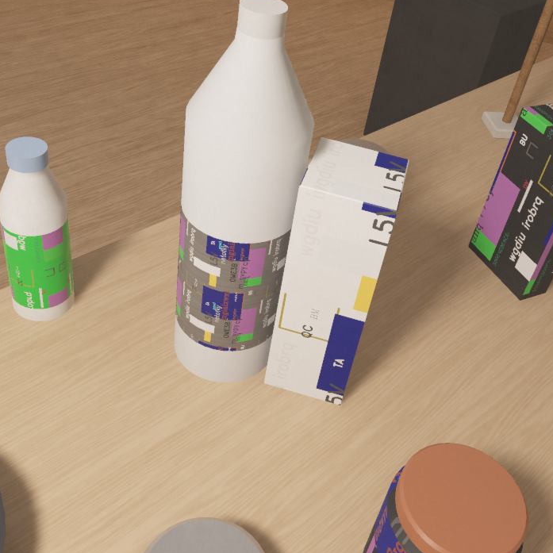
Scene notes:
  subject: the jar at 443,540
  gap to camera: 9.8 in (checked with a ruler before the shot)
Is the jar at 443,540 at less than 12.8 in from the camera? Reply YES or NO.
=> YES
